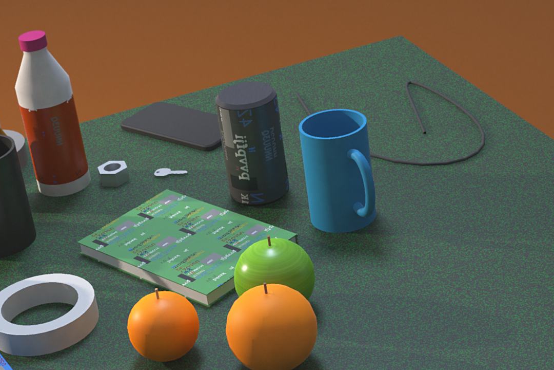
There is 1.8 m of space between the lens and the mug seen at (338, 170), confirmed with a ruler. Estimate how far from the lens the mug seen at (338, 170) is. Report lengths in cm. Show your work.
Depth = 180.0 cm (from the question)
Answer: 180.0 cm
